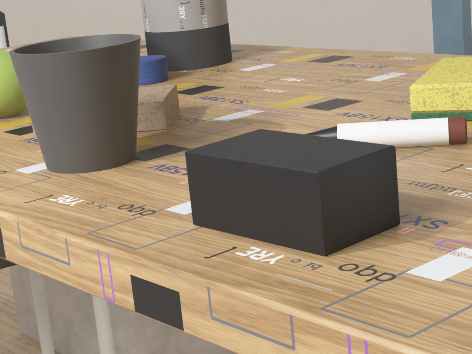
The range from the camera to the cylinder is 38 inches.
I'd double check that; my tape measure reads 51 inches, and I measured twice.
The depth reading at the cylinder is 51 inches.
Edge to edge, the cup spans 4 inches.
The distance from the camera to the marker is 33 inches.
